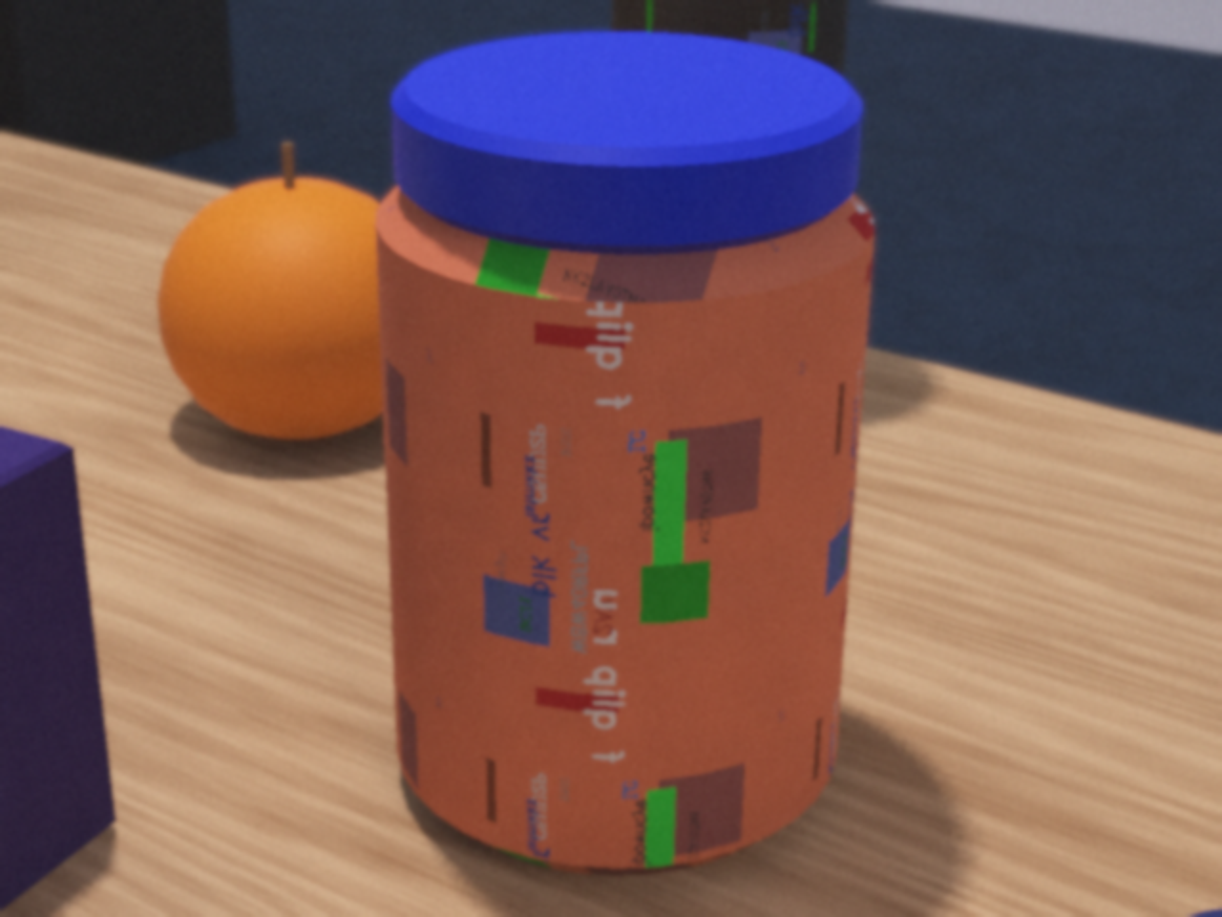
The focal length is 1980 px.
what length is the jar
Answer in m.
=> around 0.131 m
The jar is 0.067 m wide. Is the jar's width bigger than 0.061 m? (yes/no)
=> yes
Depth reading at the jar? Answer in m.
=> around 0.255 m
